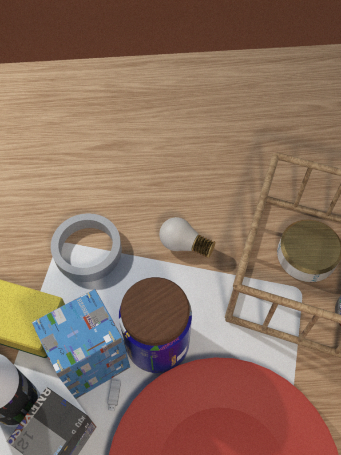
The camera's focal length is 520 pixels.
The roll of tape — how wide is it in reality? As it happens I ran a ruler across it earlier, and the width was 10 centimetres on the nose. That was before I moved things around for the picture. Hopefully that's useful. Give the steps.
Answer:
Real size ≈ 10.0 cm, as given
There's nothing to calculate: the width is 10.0 cm.
